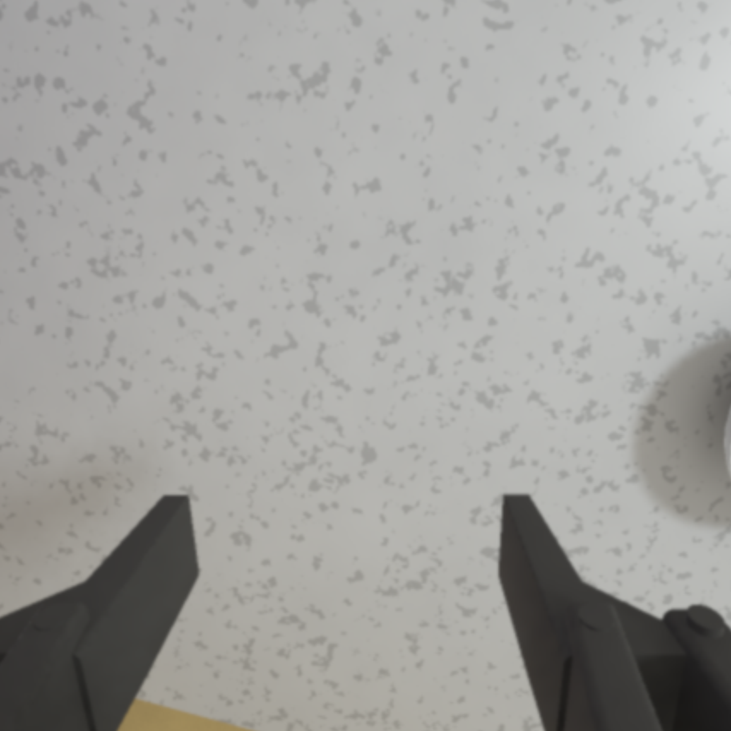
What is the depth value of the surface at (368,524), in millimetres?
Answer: Around 269mm
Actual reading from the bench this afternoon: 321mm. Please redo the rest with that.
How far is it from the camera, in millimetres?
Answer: 321mm
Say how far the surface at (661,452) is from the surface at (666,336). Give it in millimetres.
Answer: Around 71mm
